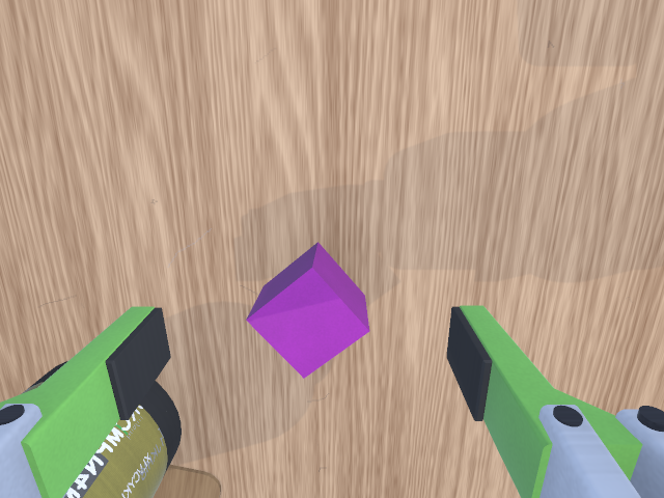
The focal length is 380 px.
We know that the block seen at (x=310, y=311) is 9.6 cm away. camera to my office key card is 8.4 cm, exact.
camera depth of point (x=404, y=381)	12.7 cm
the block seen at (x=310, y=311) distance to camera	9.6 cm
